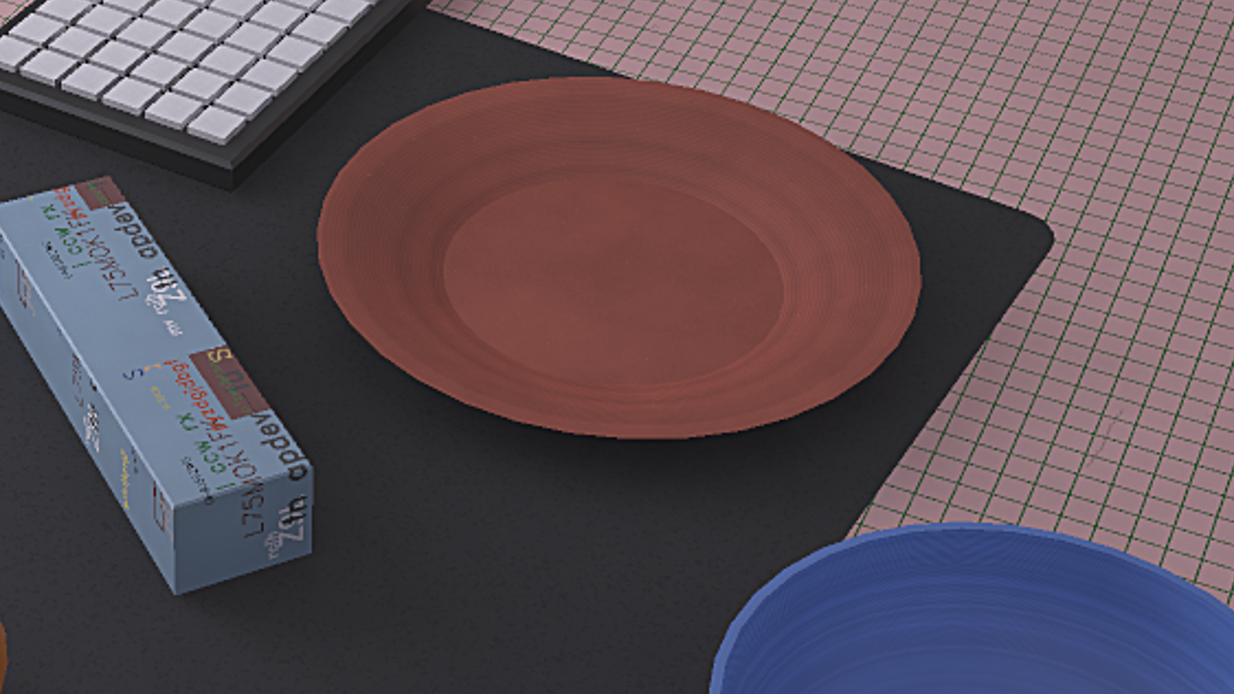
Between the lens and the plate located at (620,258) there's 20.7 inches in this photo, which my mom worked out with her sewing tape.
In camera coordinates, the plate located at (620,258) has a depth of 20.7 inches.
